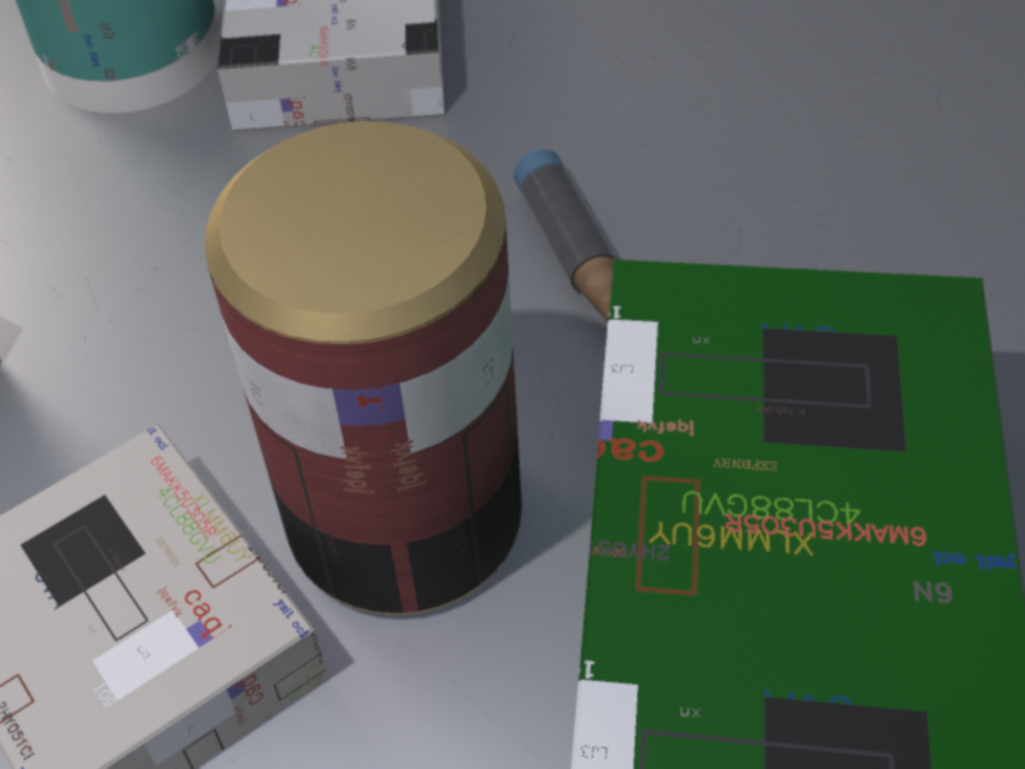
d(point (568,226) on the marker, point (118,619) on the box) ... 7.2 inches
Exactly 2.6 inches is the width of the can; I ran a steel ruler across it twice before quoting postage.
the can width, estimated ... 2.6 inches
